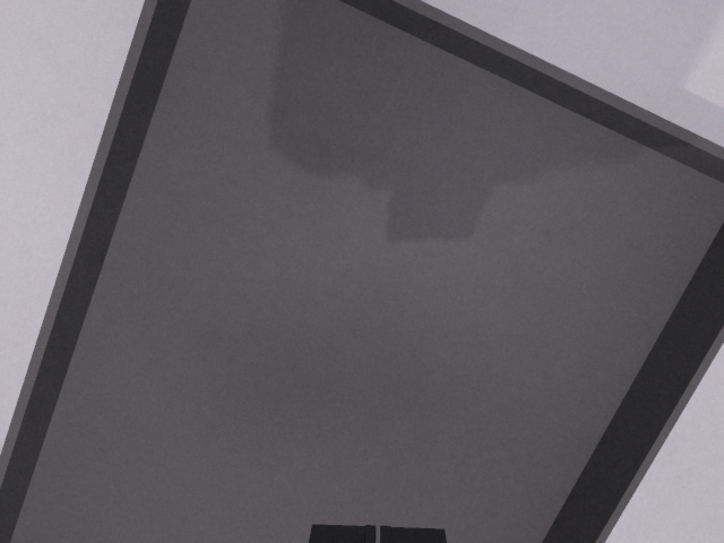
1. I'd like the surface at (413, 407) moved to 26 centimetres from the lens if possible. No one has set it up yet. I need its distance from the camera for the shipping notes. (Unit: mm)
193
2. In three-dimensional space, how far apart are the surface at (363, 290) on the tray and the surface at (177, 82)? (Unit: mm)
91
